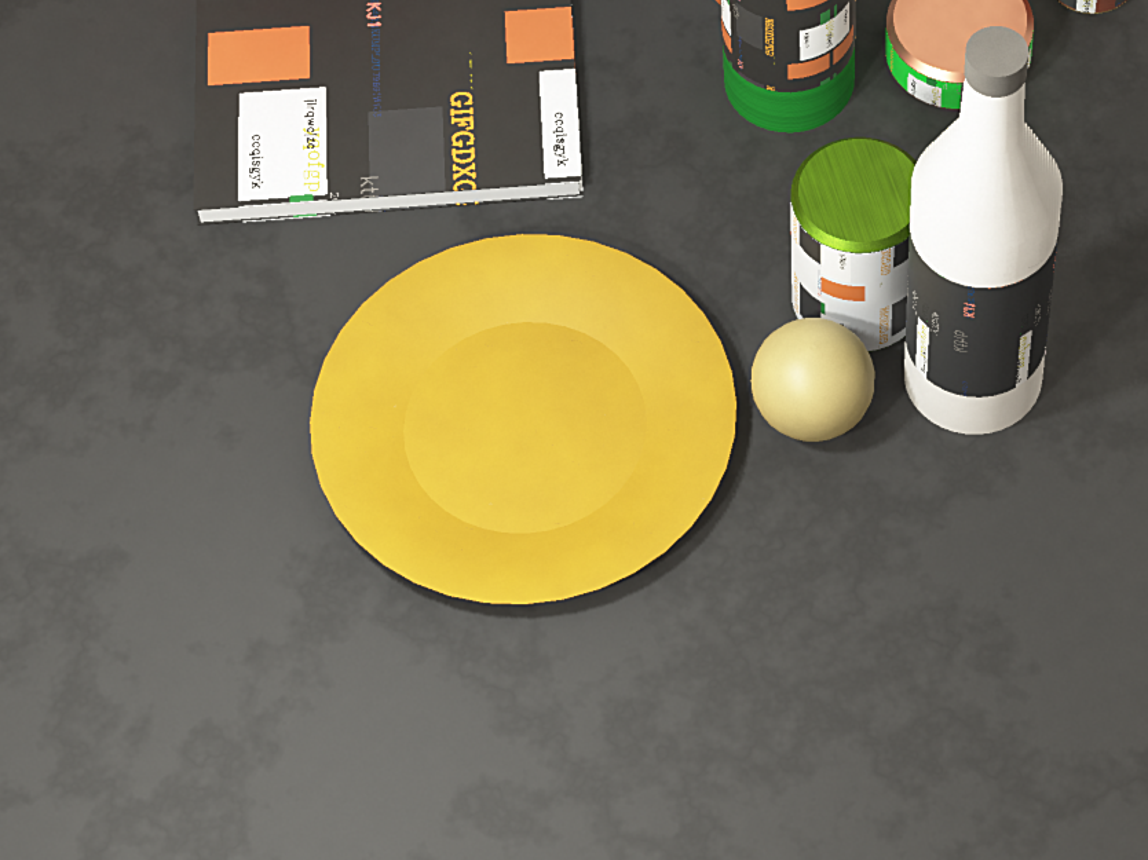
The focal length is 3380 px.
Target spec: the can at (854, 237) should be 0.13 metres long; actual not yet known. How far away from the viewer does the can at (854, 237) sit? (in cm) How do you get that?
True size ≈ 10.3 cm
Opposite edges: (843, 325), (855, 138)
Size in the image = √((855 − 843)² + (325 − 138)²) = 187 px
Depth = focal length × true size / size in the image = 3380 × 10.3 / 187 = 186.2 cm
